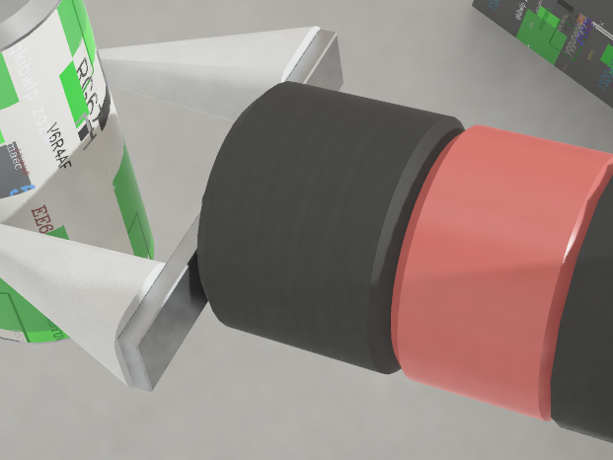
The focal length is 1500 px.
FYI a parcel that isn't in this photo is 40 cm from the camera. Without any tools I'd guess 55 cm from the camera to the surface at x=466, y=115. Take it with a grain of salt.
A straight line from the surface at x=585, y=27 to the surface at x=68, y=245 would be 37 cm long.
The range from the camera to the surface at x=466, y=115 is 72 cm.
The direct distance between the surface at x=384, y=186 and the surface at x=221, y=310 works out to 6 cm.
